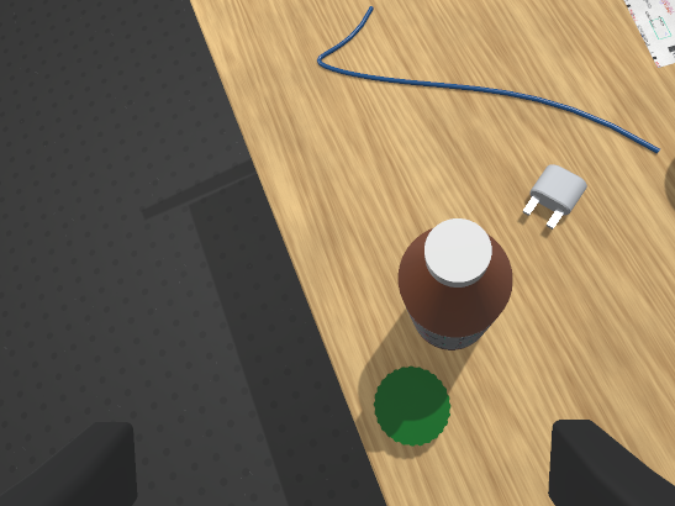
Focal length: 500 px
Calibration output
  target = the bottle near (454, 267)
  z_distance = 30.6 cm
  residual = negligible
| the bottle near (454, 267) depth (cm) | 30.6 |
